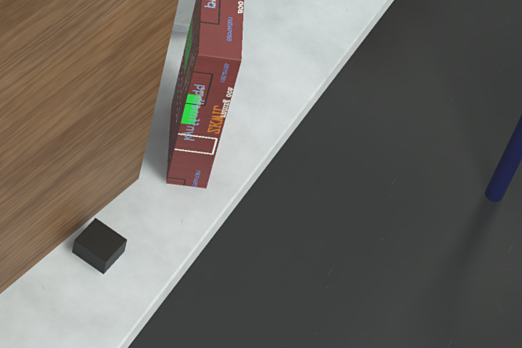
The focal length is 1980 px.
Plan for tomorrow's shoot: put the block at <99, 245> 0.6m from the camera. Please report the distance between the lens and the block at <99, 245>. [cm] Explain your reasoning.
Physical size ≈ 4.0 cm
Edge pixels: (81, 233), (117, 258)
Size in pixels = √((117 - 81)² + (258 - 233)²) = 44 px
Depth = focal length · physical size / size in pixels = 1980 · 4.0 / 44 = 180.0 cm
